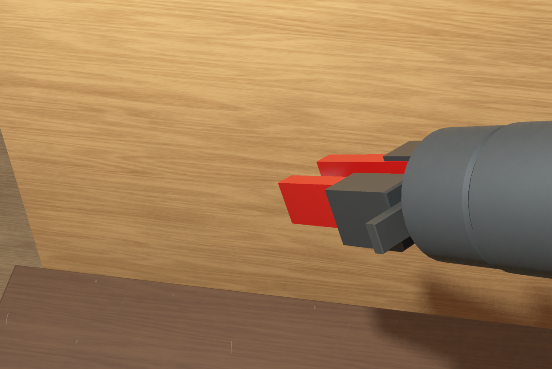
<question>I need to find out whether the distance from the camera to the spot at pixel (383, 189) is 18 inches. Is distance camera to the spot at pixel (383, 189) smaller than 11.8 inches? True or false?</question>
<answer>false</answer>
